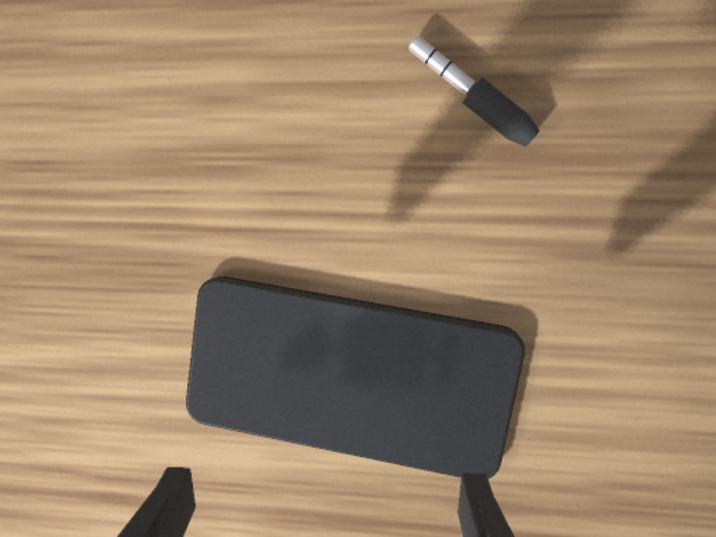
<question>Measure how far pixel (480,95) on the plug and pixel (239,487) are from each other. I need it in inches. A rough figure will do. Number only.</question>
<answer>8</answer>
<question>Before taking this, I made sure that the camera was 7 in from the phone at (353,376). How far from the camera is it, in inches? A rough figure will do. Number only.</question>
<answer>7</answer>
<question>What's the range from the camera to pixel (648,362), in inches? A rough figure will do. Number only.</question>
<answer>7</answer>
